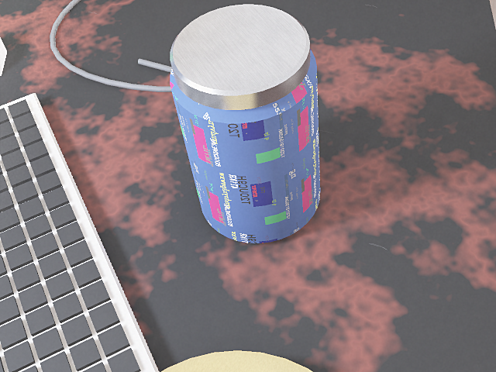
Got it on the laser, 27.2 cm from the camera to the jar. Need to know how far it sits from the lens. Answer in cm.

27.2 cm

